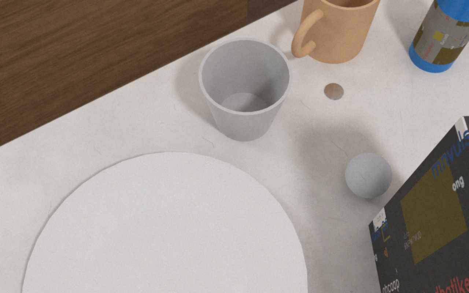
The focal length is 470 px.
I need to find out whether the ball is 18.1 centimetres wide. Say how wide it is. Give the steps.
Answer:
Depth ≈ 43.3 cm
Endpoints: (345, 175), (392, 175)
Size in pixels = 392 − 345 = 47 px
Actual size = depth × size in pixels ÷ focal length = 43.3 × 47 ÷ 470 = 4.3 cm
